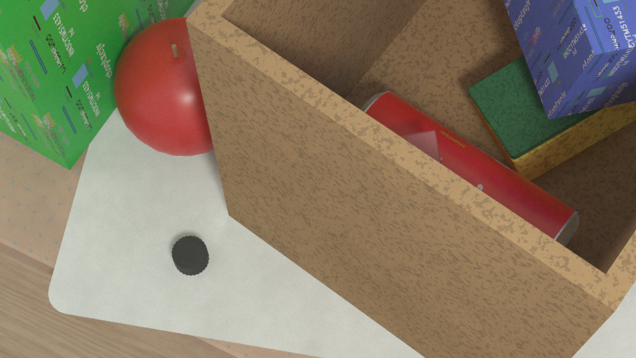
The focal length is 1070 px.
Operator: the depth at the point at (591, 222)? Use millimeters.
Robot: 627
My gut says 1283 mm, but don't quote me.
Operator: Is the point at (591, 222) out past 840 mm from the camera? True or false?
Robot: False
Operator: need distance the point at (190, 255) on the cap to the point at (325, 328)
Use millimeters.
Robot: 87
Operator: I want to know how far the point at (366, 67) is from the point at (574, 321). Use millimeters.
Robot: 283
